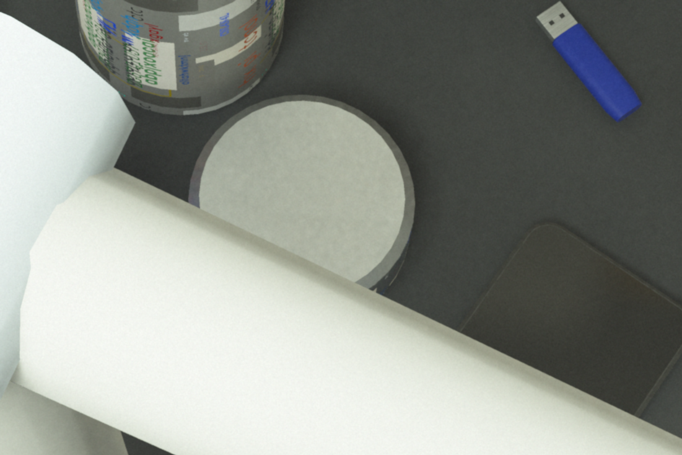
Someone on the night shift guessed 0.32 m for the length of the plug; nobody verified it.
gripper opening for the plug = 0.014 m
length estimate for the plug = 0.055 m
